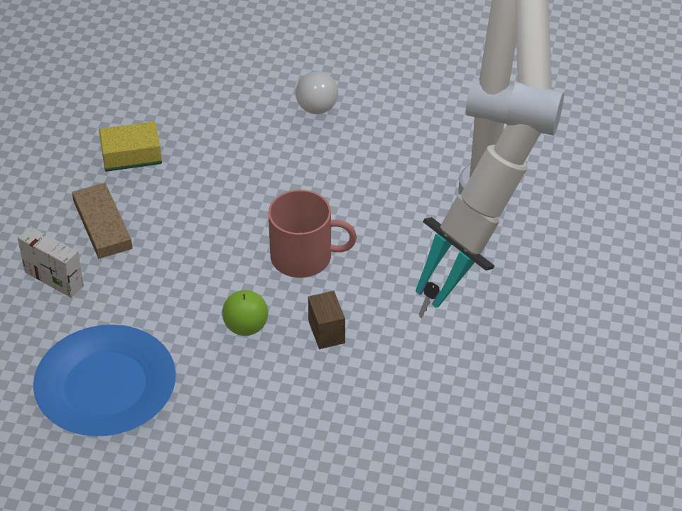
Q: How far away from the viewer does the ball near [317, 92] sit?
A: 8.2 feet
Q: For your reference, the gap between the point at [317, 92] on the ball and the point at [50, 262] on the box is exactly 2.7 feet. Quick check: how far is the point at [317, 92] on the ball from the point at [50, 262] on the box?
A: 2.7 feet
